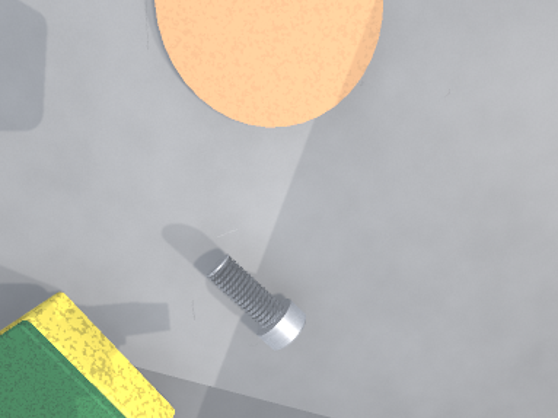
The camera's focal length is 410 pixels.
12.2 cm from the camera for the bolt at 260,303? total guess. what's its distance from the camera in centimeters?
around 20.2 cm

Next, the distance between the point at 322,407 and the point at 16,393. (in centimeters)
around 16 cm

